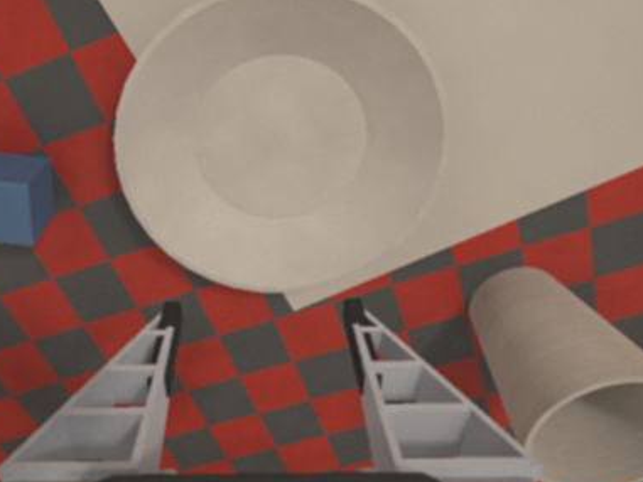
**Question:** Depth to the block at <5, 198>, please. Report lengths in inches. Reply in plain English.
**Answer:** Roughly 9 inches.

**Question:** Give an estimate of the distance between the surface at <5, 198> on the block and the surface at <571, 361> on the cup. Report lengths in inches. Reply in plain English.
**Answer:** Close to 10 inches.

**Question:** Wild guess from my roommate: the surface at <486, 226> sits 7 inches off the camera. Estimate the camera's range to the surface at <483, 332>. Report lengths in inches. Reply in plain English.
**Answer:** 12 inches from the camera.

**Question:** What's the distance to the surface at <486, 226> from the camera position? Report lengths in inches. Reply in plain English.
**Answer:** Around 12 inches.

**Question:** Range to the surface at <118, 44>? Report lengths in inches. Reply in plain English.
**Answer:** Looks like 9 inches.

